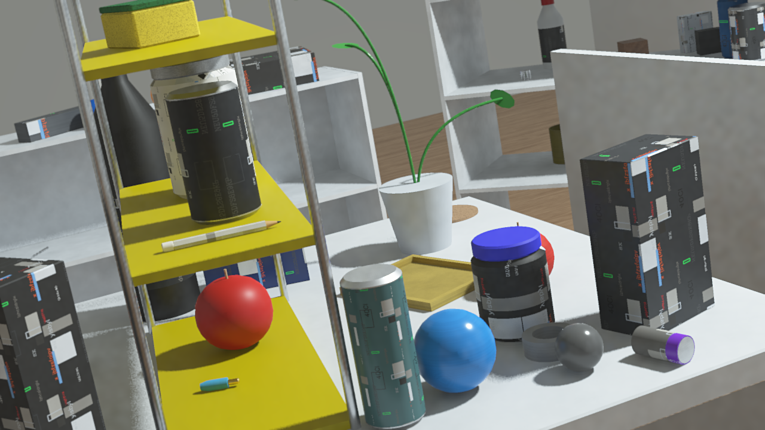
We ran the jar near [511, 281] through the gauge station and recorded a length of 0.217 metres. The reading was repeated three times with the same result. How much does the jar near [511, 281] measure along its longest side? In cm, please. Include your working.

True size = 21.7 cm (as stated)
Answer: 21.7 cm
